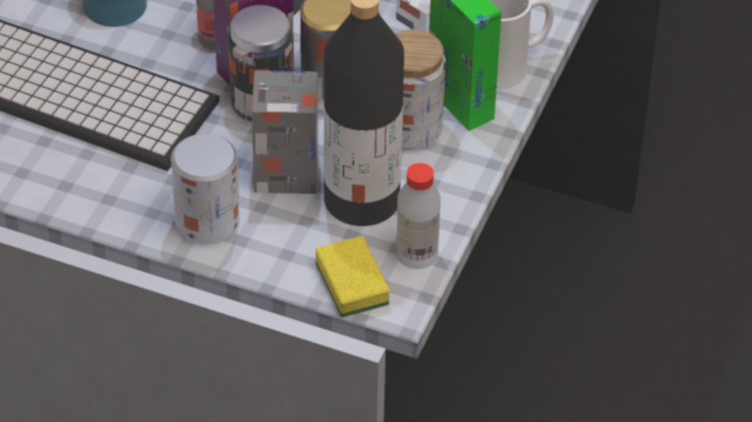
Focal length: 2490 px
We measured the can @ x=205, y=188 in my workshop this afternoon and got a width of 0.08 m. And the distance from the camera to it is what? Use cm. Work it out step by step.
Physical span = 8.0 cm (as stated)
Edges: (172, 190), (238, 187)
Span in pixels = √((238 − 172)² + (190 − 187)²) = 66 px
Distance from the camera = focal length × physical span / span in pixels = 2490 × 8.0 / 66 = 301.8 cm
